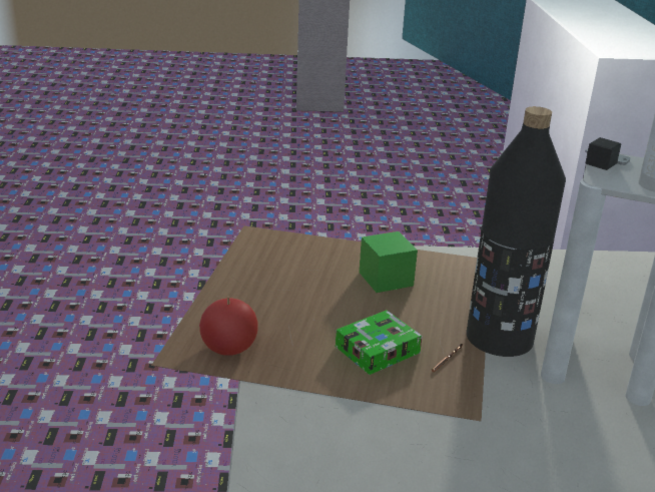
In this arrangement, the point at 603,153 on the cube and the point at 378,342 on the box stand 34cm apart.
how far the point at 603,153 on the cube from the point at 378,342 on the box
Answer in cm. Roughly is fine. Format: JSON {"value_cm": 34}
